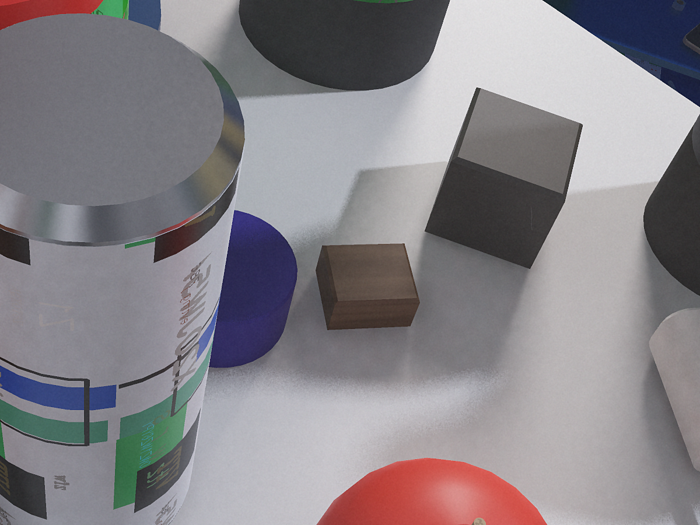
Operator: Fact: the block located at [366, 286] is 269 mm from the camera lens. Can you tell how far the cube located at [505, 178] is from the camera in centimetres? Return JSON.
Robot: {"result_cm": 27.6}
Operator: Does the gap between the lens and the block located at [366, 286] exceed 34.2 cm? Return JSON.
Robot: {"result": false}
